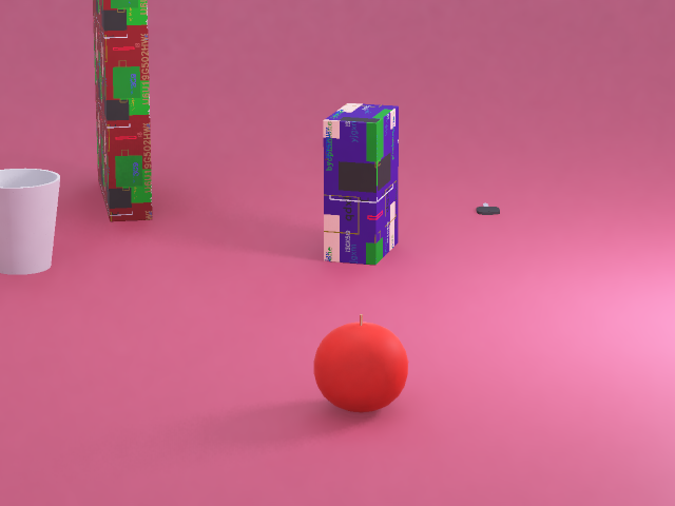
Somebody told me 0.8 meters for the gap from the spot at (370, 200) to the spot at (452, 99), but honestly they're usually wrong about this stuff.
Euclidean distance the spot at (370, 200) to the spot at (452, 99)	0.9 meters
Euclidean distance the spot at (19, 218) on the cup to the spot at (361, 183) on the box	0.4 meters
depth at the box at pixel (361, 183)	2.4 meters
